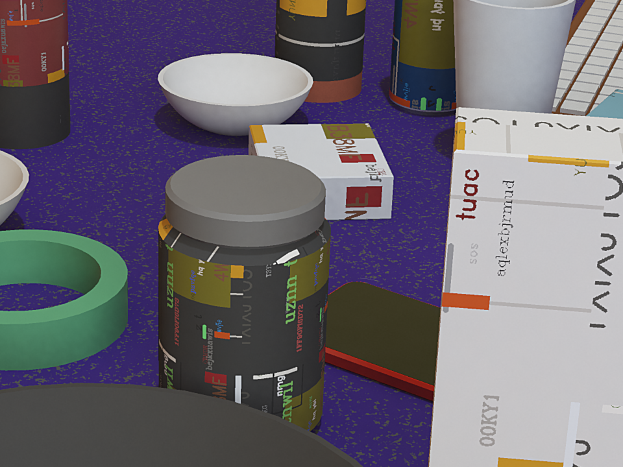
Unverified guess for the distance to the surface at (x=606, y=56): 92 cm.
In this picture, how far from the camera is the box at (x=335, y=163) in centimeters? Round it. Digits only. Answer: 92
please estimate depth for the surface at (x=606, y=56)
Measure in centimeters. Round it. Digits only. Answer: 114
